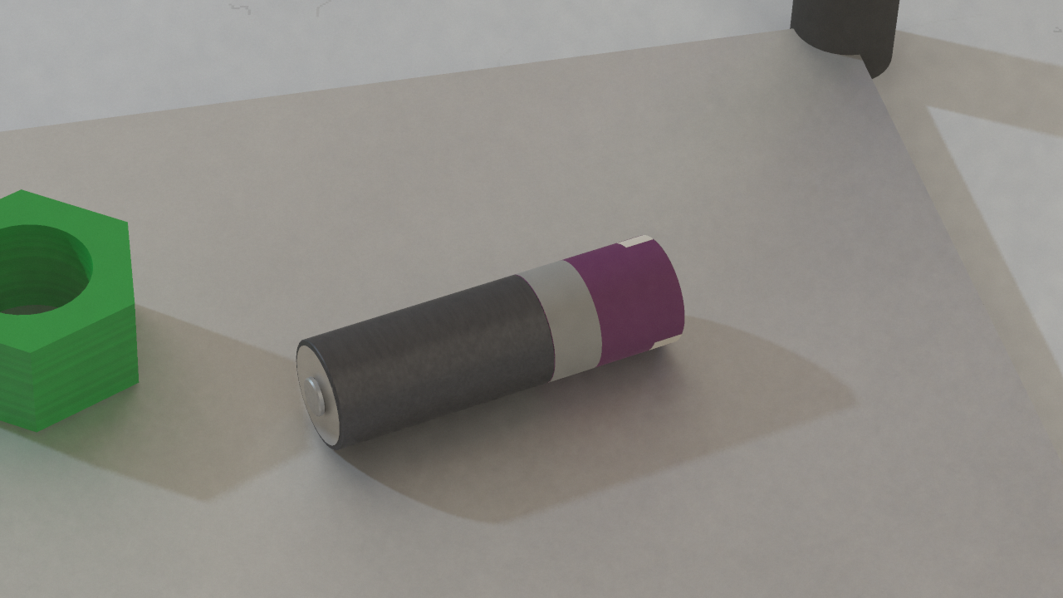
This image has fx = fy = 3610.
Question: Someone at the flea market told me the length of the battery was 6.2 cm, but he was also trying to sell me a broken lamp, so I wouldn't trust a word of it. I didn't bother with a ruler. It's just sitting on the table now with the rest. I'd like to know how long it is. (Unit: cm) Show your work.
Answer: Depth ≈ 66.0 cm
Endpoints: (304, 399), (678, 284)
Apparent size = √((678 − 304)² + (399 − 284)²) = 391 px
Physical size = depth × apparent size / focal length = 66.0 × 391 / 3610 = 7.1 cm
